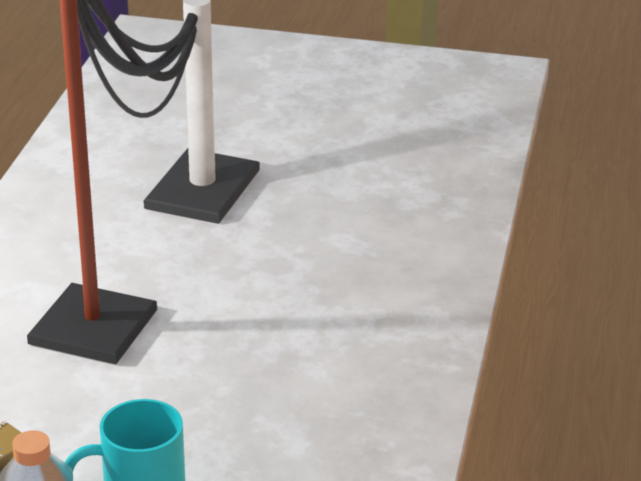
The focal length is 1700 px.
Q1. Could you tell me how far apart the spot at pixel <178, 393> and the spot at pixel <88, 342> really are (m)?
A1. 0.11 m

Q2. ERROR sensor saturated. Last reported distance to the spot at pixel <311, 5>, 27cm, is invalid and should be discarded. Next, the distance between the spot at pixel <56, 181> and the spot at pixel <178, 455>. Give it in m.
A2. 0.62 m

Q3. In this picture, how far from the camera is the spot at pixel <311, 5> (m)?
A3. 4.38 m

